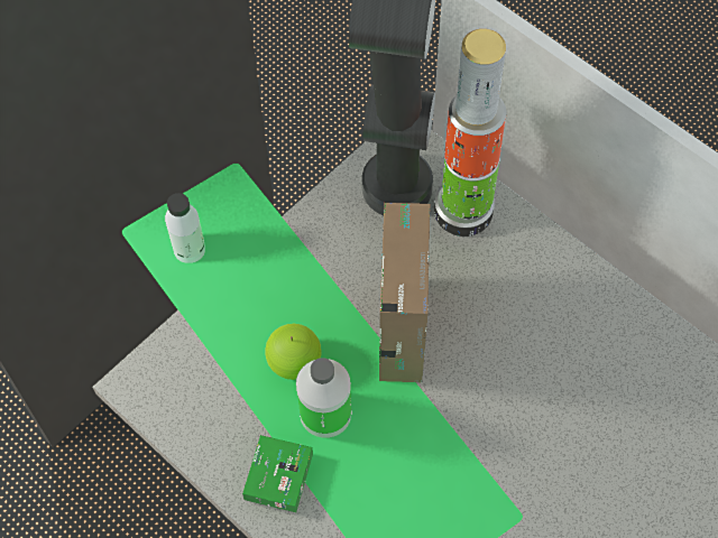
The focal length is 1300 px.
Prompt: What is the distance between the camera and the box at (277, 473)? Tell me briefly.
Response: It's about 1.68 m away.

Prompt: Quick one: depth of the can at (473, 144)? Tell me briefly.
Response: Roughly 1.67 m.

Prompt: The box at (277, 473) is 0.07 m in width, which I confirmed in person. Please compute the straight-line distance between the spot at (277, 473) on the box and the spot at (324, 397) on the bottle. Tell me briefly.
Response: Straight line: 0.13 m.

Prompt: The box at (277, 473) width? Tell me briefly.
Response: 0.07 m, going by the figure you gave.

